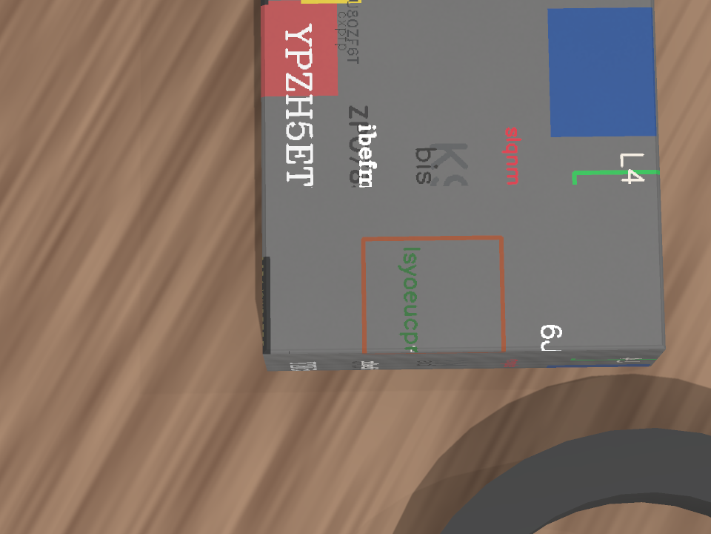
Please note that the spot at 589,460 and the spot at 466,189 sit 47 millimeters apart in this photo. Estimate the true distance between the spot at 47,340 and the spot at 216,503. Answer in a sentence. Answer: The segment joining the spot at 47,340 and the spot at 216,503 has a length of 39 millimeters.
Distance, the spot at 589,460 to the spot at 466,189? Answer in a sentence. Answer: In the real scene, the spot at 589,460 and the spot at 466,189 are separated by 47 millimeters, point to point.
